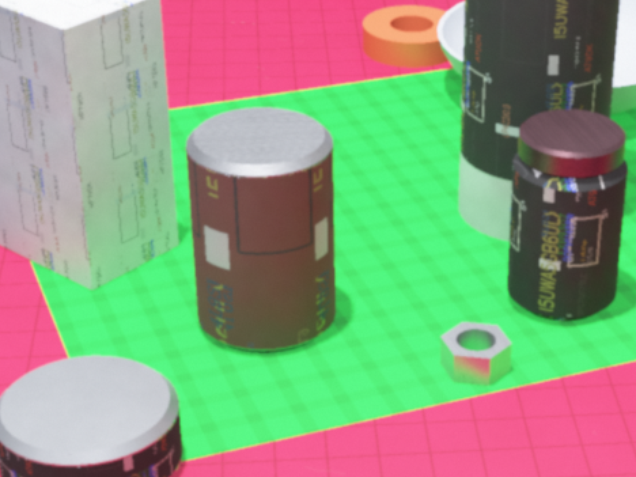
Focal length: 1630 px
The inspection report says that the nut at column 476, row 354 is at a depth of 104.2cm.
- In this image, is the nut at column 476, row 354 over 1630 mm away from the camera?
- no
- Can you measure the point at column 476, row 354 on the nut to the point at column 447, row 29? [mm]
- roughly 481 mm
